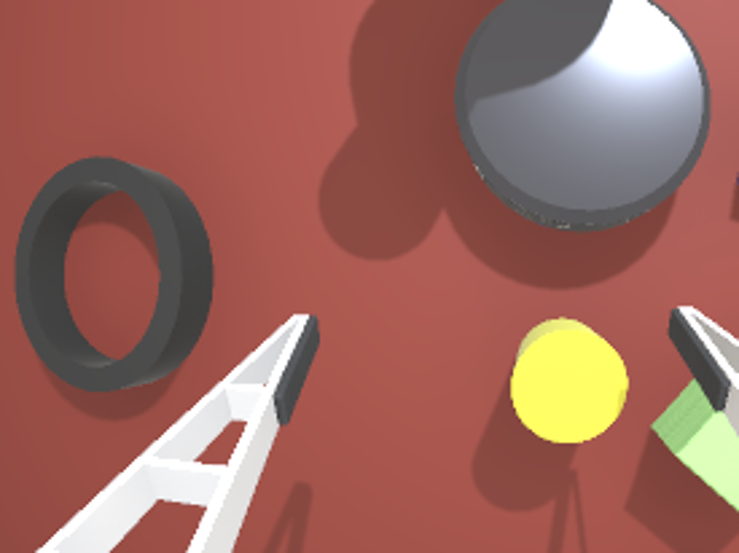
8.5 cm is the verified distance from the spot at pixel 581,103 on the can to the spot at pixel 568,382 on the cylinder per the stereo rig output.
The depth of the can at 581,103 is 17.2 cm.
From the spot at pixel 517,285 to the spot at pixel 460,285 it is 2 cm.
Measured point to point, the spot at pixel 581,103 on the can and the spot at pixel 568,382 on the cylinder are 8.5 cm apart.
